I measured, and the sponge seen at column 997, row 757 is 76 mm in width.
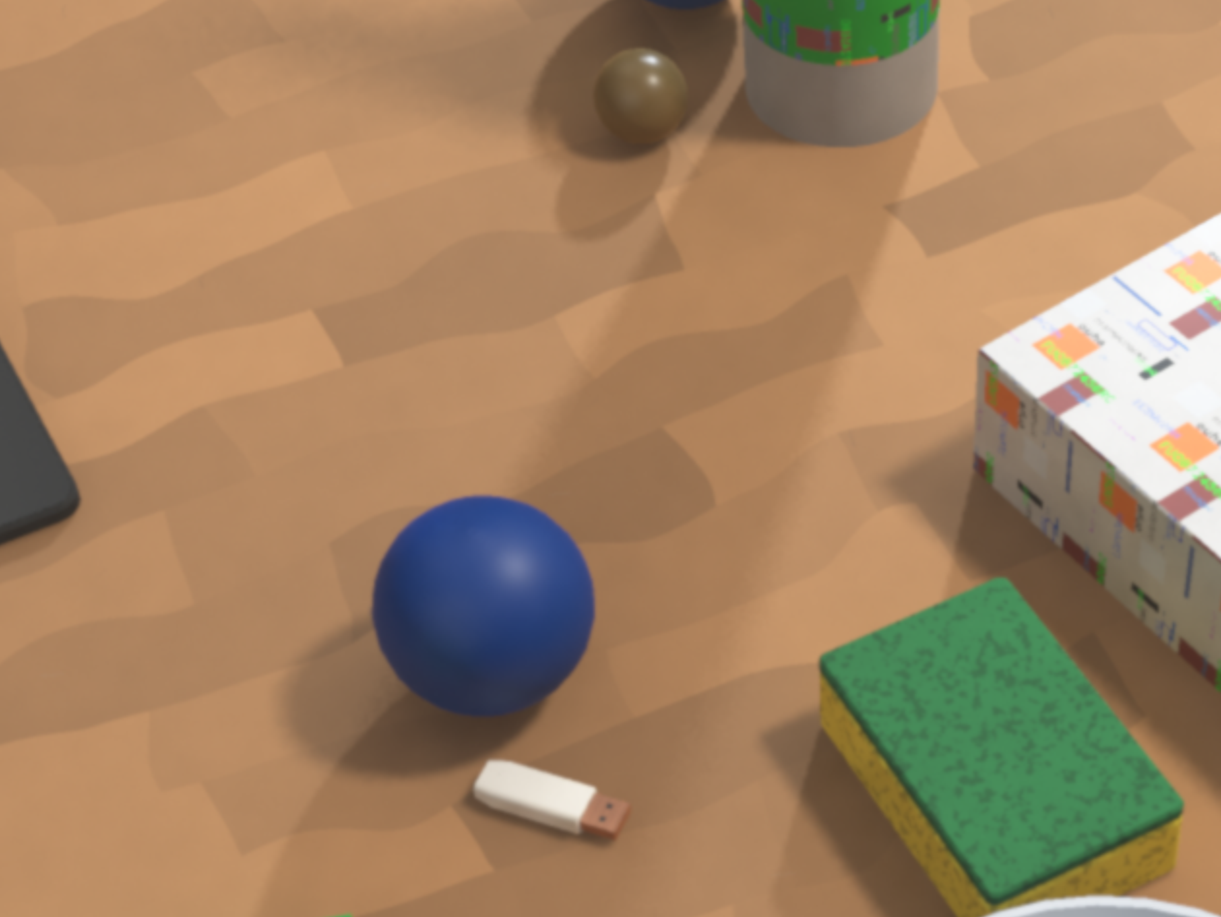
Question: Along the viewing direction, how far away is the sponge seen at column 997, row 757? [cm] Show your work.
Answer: Real size: about 7.6 cm (your figure)
Edge pixels: (897, 832), (1096, 691)
Apparent size = sqrt((1096 - 897)^2 + (832 - 691)^2) = 244 px
Focal length: about 2860 px
Depth = focal length * real size / apparent size = 2860 * 7.6 / 244 = 89.1 cm
